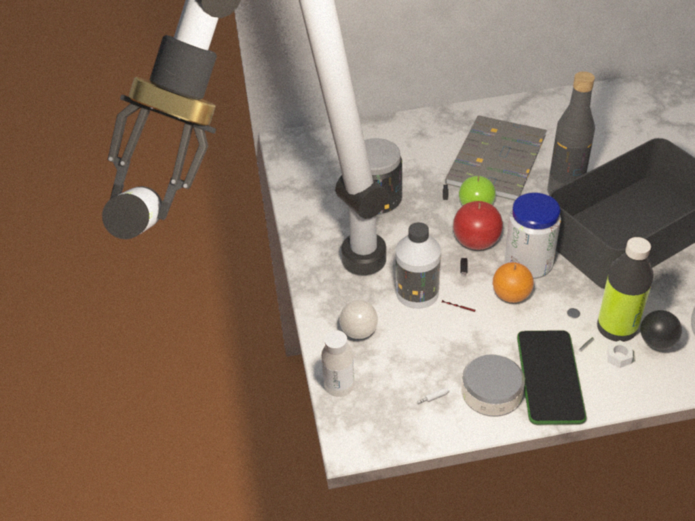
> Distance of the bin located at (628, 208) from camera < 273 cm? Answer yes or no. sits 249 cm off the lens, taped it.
yes
